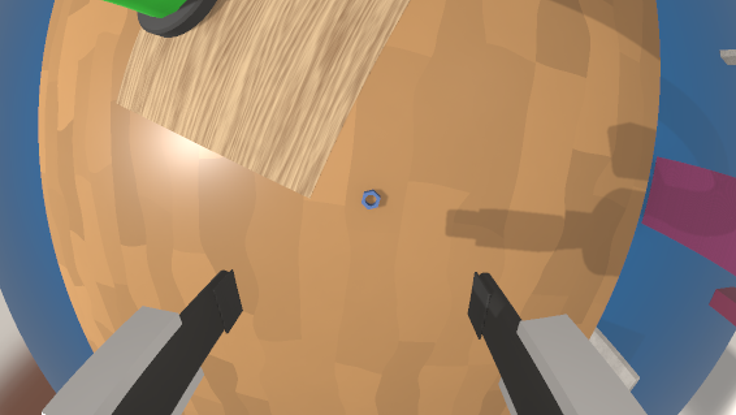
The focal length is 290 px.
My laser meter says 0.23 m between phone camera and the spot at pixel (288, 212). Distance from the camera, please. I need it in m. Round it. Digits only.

0.23

